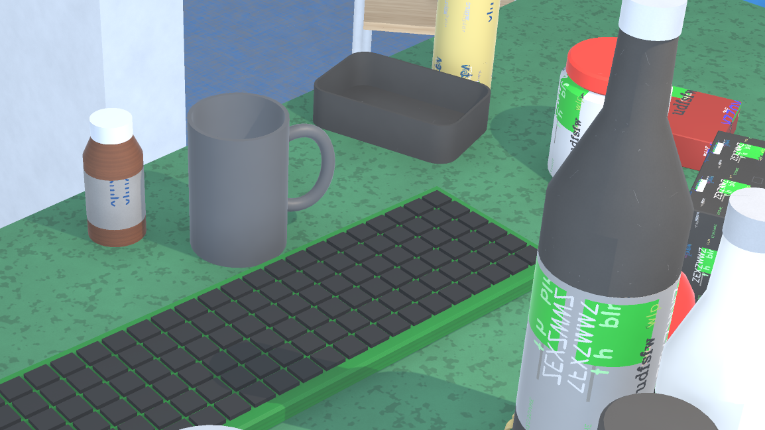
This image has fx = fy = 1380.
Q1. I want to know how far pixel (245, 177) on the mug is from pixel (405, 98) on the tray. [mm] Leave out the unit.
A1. 299

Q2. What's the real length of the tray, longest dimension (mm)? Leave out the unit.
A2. 149

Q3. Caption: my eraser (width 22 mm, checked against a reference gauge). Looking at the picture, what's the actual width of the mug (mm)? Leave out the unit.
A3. 108

